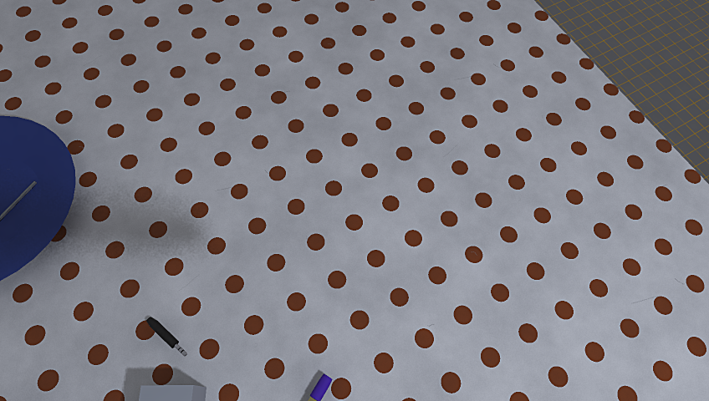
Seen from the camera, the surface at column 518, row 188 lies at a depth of 503 mm.
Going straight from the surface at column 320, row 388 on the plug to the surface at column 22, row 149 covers 393 mm.
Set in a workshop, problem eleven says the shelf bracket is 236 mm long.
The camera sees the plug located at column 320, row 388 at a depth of 403 mm.
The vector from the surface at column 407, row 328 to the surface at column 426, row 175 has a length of 163 mm.
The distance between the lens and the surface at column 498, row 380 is 423 mm.
